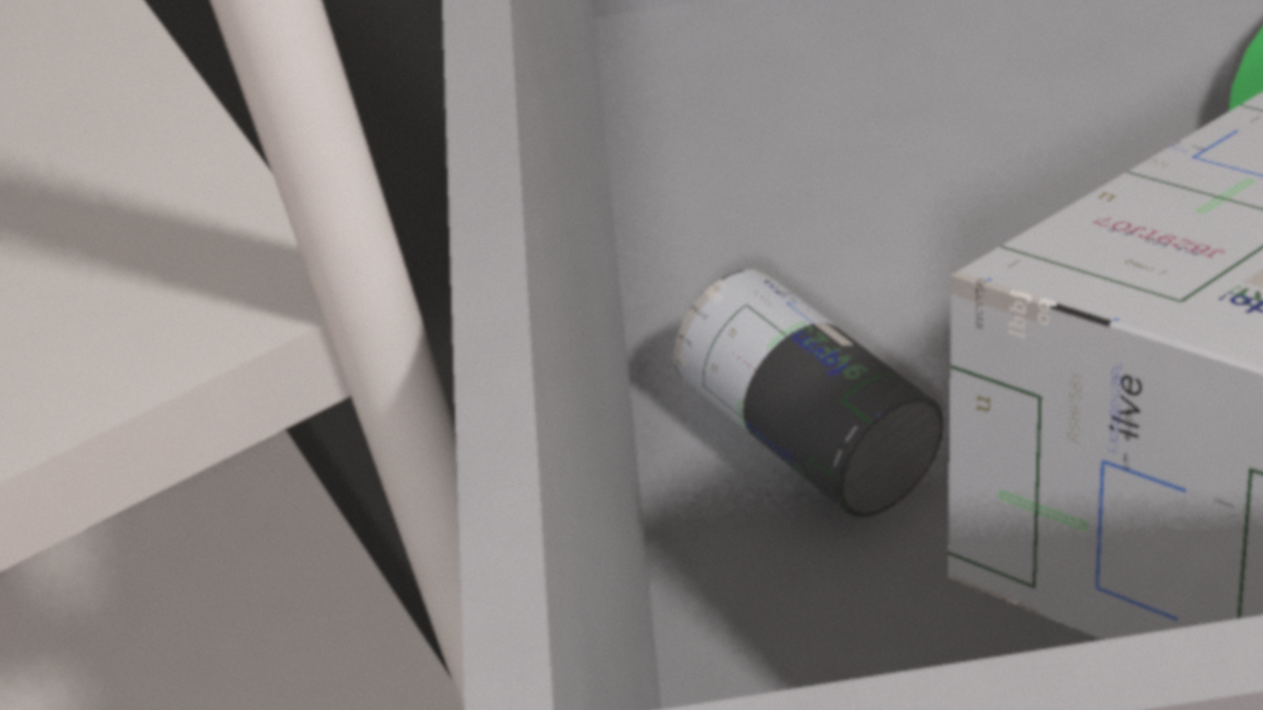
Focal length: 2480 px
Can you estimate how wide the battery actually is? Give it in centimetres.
About 3.2 centimetres.
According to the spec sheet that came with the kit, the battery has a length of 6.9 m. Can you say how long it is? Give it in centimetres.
That 6.9 m doesn't fit this picture. I'd estimate 6.9 centimetres.
